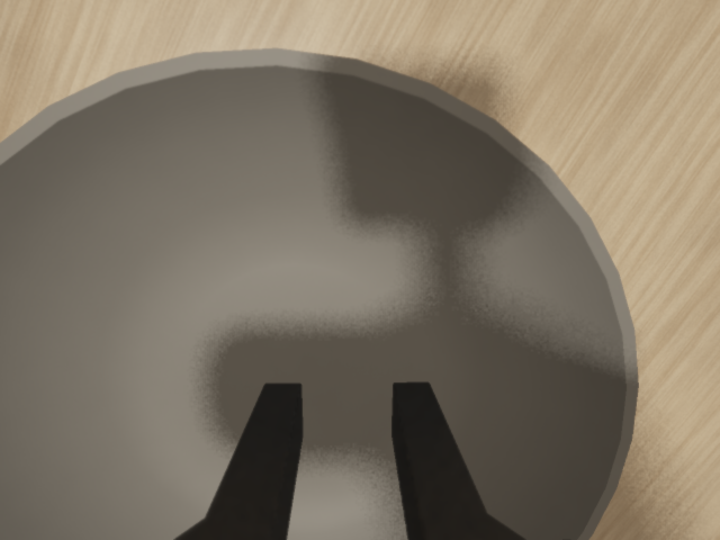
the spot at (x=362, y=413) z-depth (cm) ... 14
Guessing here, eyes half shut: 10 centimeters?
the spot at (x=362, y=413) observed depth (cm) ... 14
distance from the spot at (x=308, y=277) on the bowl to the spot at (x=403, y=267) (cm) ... 3
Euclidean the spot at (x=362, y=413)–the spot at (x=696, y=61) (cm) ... 14
